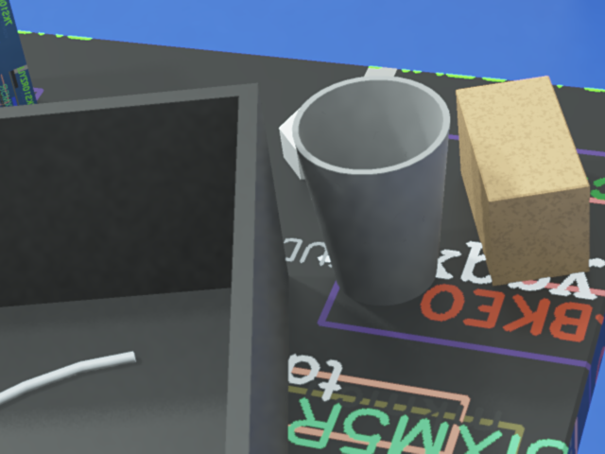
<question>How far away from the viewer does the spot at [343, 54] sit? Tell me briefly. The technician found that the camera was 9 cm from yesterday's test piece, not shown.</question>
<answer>Its depth is about 240 cm.</answer>
